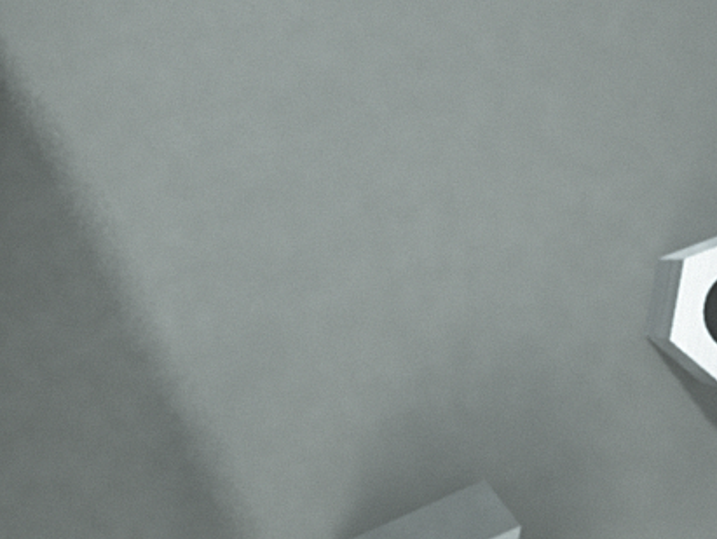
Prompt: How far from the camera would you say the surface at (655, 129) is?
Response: 173 mm

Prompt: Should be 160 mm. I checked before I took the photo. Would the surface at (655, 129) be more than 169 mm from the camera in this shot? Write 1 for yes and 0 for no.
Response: 0

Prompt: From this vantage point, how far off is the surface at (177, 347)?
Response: 156 mm

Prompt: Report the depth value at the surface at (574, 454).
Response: 160 mm

